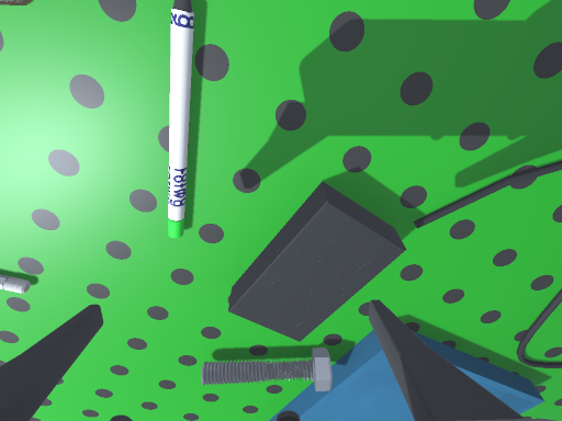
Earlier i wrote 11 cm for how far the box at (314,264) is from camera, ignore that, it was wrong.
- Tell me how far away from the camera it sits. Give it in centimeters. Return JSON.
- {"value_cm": 16.7}
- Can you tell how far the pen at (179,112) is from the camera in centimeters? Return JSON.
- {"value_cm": 13.5}
